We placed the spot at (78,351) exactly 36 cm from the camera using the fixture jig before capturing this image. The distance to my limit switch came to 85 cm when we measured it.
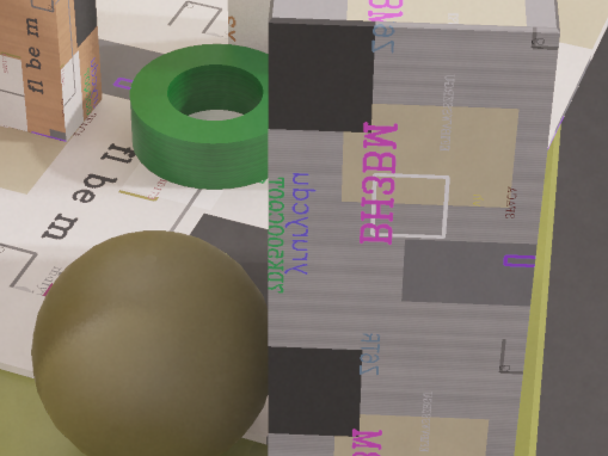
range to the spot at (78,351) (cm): 36
